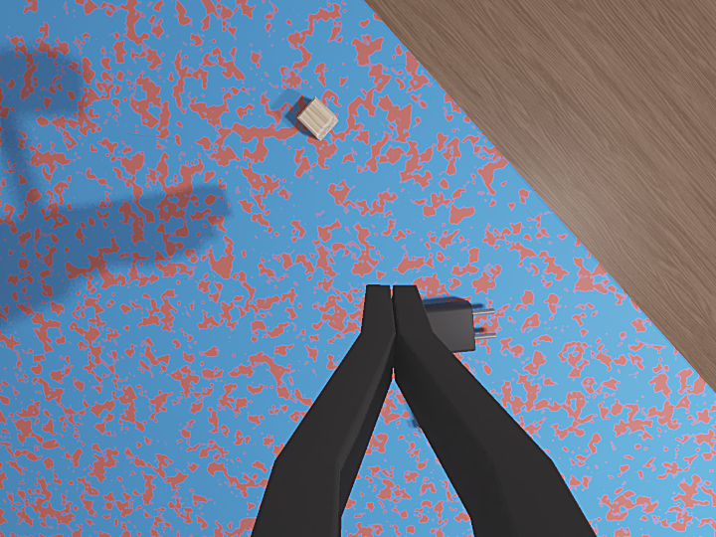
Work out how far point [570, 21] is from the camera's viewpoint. About 105.4 cm.
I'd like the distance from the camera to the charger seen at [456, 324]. Roughly 29.2 cm from the viewpoint.
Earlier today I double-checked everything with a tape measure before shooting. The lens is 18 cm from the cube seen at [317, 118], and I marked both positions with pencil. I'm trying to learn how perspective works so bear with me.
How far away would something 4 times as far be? It works out to 72 cm.
